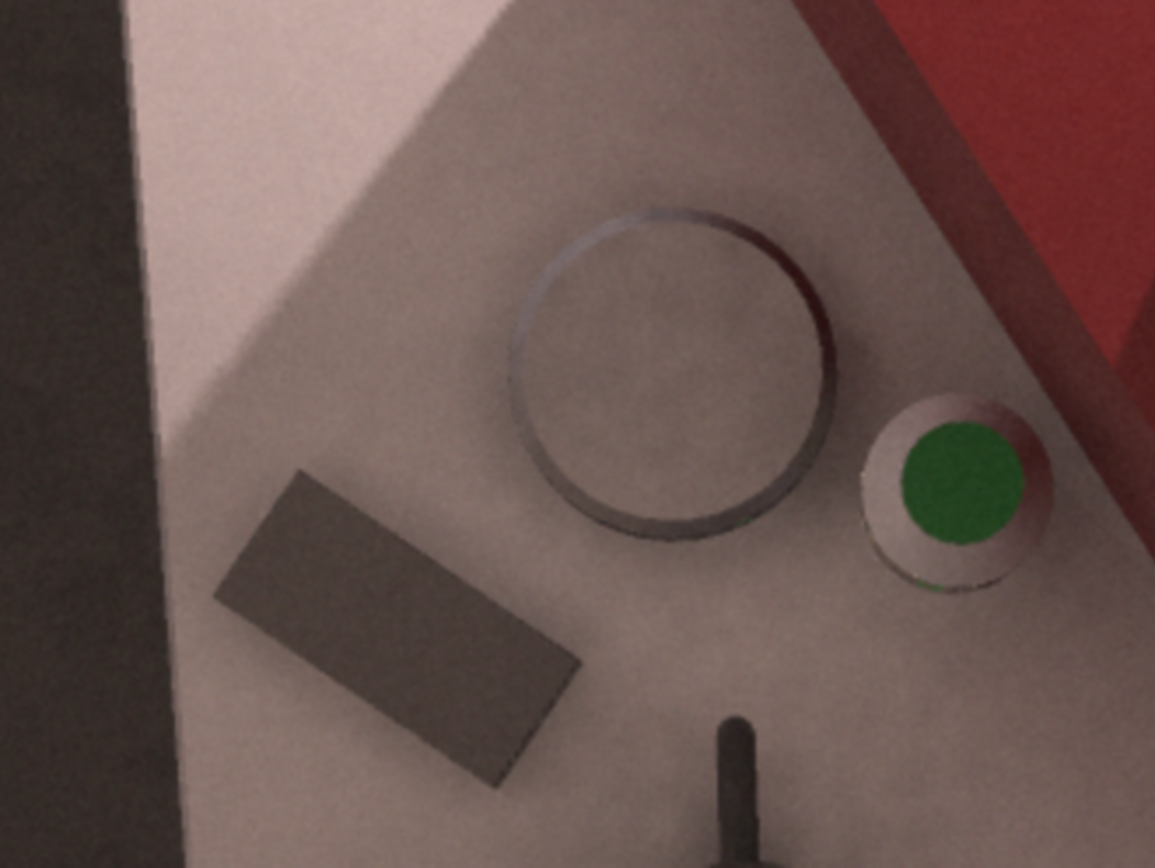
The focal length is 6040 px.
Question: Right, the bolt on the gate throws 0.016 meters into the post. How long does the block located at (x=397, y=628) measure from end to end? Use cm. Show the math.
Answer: Distance from the camera ≈ 155.0 cm
Edges: (257, 534), (541, 727)
Apparent size = √((541 - 257)² + (727 - 534)²) = 343 px
Actual size = distance from the camera · apparent size / focal length = 155.0 · 343 / 6040 = 8.8 cm
